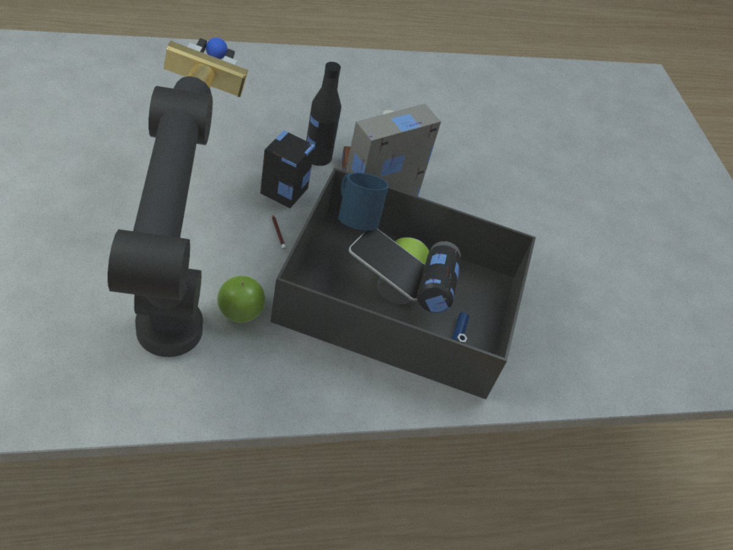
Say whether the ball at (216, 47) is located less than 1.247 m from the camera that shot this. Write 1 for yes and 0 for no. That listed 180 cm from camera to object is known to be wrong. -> 0
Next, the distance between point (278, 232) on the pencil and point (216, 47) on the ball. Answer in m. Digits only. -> 0.357
